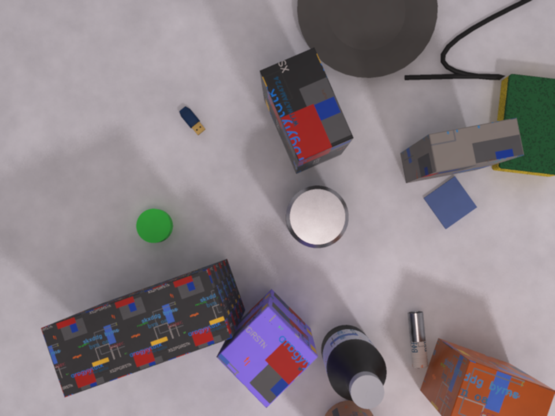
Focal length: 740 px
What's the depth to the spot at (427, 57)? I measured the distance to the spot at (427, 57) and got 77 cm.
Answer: 77 cm from the camera.
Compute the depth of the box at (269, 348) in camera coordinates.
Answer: That's 59.2 cm.
